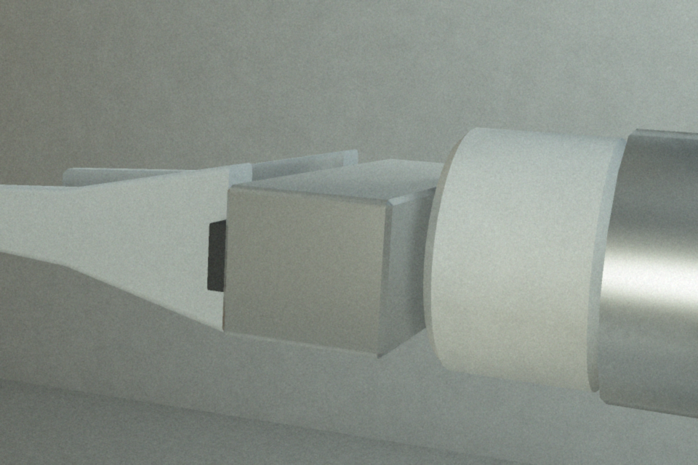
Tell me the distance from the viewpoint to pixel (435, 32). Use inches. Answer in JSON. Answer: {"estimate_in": 97.3}
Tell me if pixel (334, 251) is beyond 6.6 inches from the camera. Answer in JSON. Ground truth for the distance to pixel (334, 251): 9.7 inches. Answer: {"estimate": true}
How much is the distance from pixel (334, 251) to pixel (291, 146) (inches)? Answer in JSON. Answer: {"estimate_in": 95.4}
